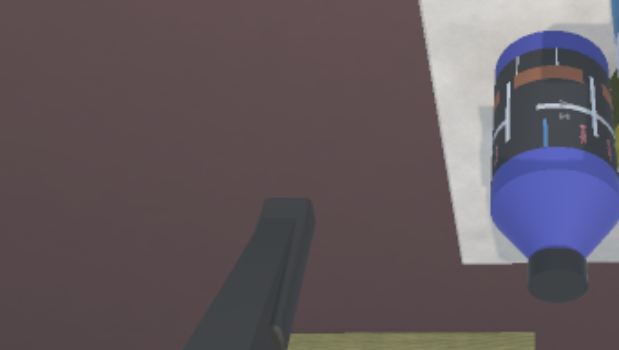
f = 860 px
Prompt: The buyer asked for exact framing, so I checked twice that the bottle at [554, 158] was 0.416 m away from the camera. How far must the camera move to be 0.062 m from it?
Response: 0.354 m

